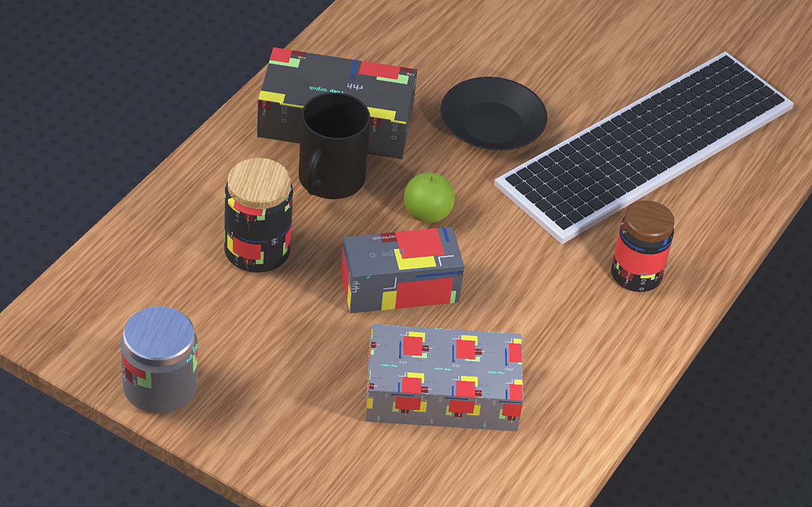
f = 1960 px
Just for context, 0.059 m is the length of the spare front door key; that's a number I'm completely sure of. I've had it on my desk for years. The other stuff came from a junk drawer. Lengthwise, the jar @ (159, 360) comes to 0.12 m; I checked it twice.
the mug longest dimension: 0.13 m
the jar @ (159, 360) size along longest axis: 0.12 m
